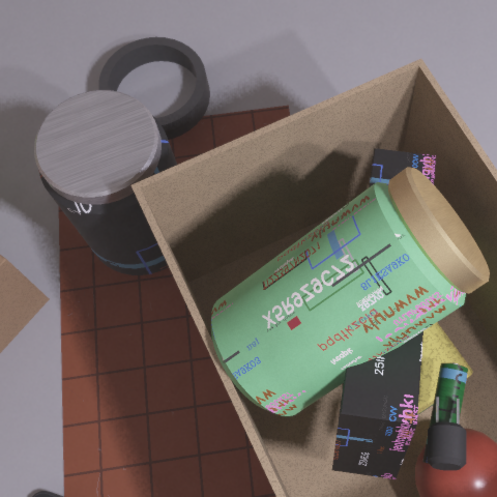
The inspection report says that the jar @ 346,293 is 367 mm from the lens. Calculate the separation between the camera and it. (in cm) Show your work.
Distance = 36.7 cm, as given
No estimate is needed, so the answer is 36.7 cm.
